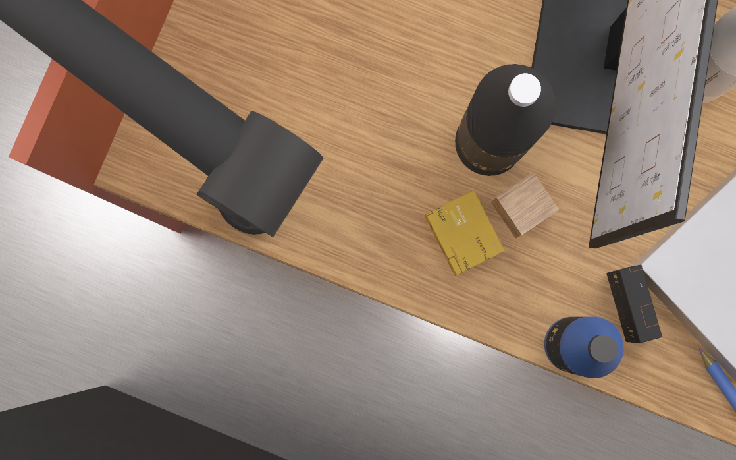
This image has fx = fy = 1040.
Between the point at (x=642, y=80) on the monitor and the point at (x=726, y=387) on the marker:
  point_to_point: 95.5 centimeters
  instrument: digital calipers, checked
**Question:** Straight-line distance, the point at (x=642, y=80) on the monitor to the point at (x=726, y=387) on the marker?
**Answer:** I get 95.5 centimeters.

